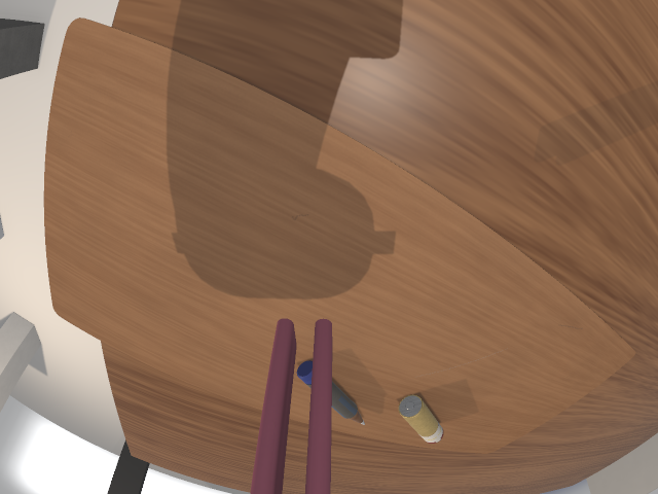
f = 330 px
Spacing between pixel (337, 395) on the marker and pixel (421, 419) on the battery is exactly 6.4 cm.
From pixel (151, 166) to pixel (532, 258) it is 18.2 cm.
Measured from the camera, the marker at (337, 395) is 19.3 cm away.
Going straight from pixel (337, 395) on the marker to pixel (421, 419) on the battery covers 6.4 cm.
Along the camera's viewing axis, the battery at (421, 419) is 19.9 cm out.
